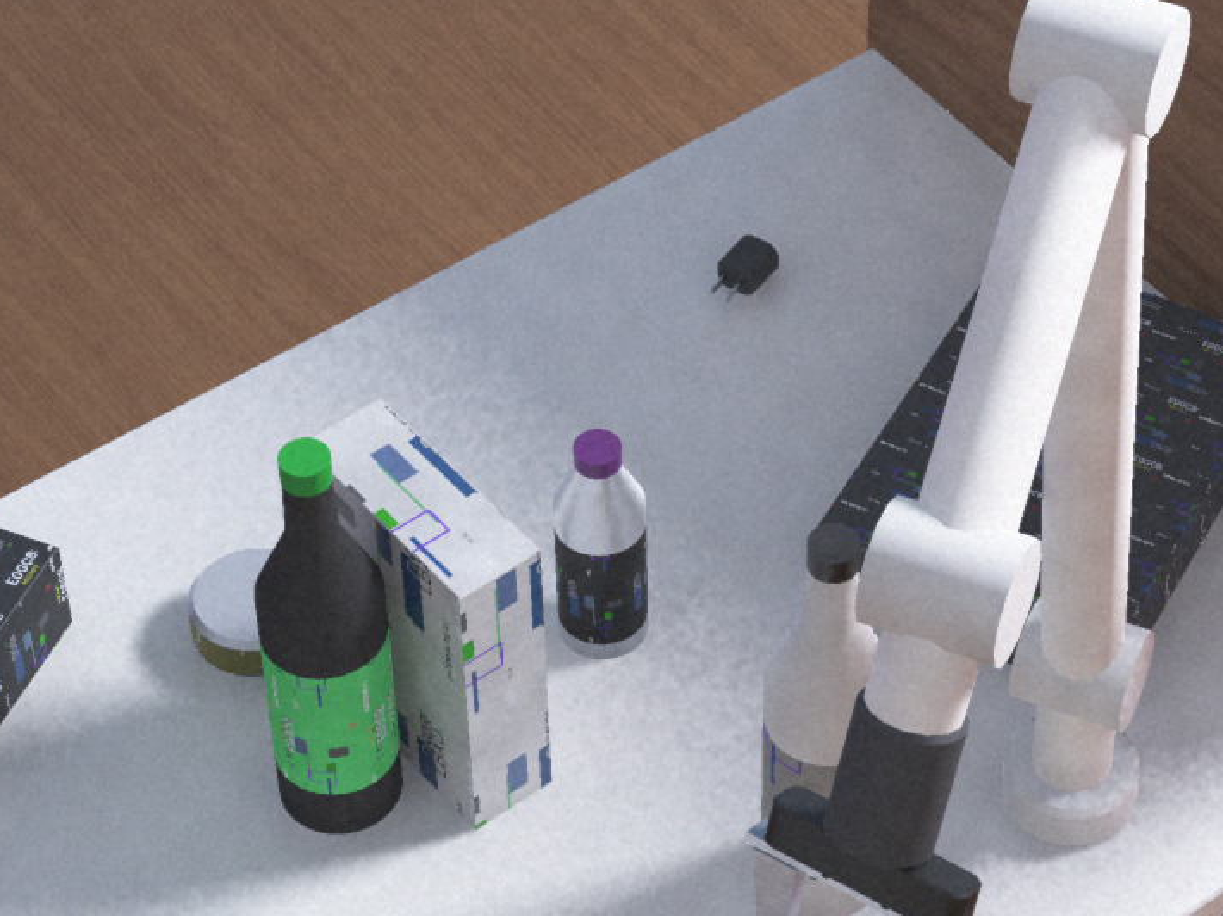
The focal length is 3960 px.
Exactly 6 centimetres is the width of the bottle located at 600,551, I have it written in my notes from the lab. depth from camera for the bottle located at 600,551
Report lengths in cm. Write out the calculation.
Physical span = 6.0 cm (your figure)
Edge pixels: (556, 545), (645, 542)
Span in pixels = √((645 - 556)² + (545 - 542)²) = 89 px
Distance = focal length · physical span / span in pixels = 3960 · 6.0 / 89 = 267.0 cm
